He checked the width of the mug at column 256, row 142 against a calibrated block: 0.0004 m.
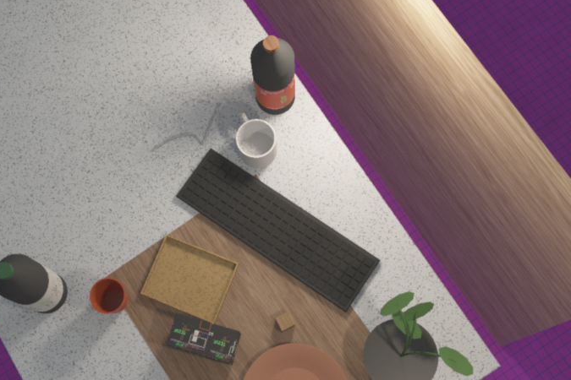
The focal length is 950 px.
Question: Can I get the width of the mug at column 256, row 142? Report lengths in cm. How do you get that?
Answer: 0.0004 m can't be right, so I'll go by the picture.
Distance: about 206.5 cm
Edge pixels: (236, 139), (276, 139)
Apparent span = 276 - 236 = 40 px
True span = distance * apparent span / focal length = 206.5 * 40 / 950 = 8.7 cm
